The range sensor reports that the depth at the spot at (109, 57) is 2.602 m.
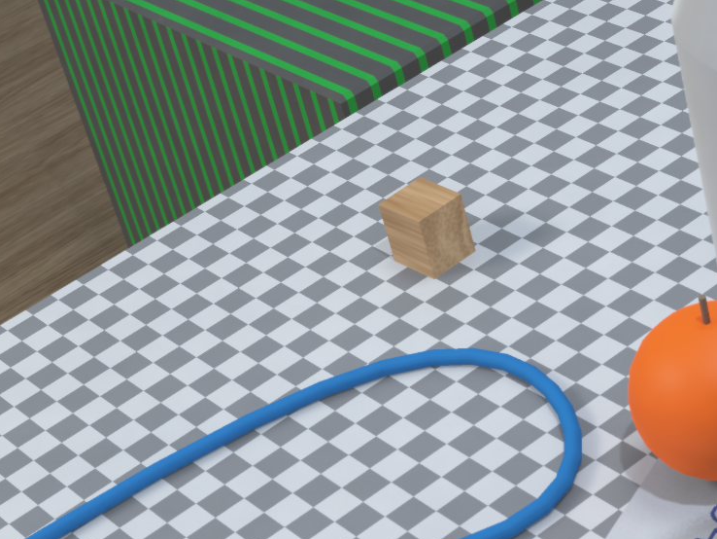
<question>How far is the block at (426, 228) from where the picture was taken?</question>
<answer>Roughly 1.104 m</answer>
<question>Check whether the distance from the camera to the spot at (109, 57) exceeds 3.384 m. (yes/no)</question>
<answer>No</answer>
